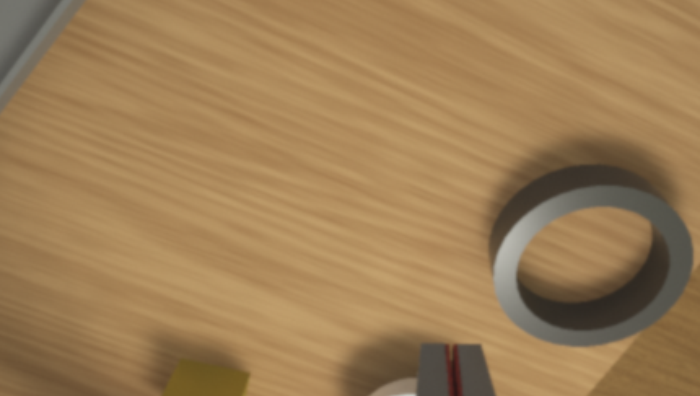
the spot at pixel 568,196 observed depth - 0.257 m
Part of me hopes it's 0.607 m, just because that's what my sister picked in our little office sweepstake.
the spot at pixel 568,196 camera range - 0.257 m
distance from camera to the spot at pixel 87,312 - 0.353 m
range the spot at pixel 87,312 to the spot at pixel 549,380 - 0.285 m
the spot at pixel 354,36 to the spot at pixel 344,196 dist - 0.083 m
